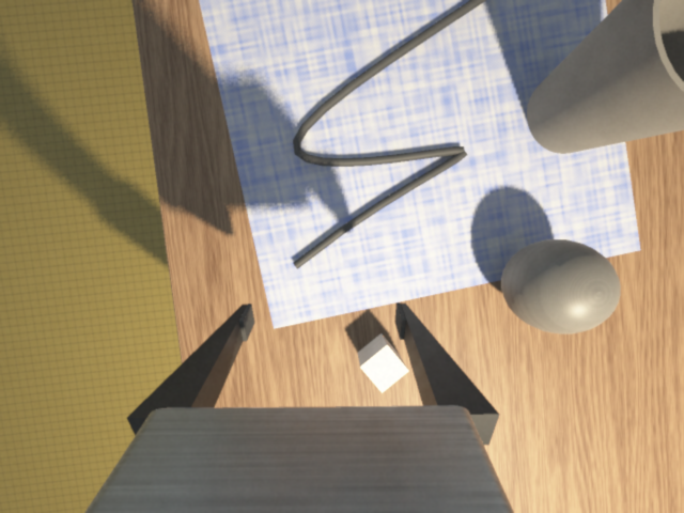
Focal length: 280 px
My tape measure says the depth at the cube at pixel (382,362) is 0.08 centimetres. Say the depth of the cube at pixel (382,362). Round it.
About 21 centimetres, going by the photo. Is 0.08 centimetres a typo?
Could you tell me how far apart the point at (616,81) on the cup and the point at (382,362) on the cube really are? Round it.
about 22 centimetres
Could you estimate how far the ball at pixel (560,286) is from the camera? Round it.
about 17 centimetres
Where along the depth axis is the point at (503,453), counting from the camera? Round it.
about 24 centimetres
